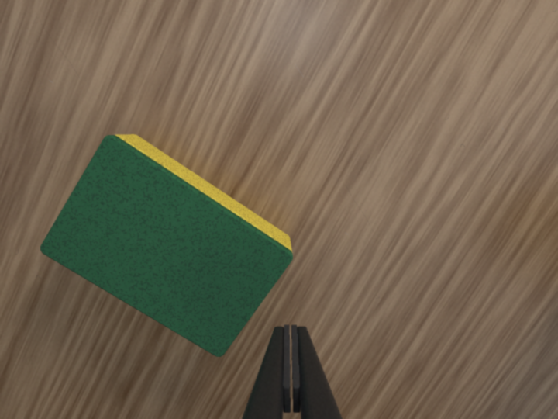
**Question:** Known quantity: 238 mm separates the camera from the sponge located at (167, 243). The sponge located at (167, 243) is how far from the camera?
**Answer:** 238 mm

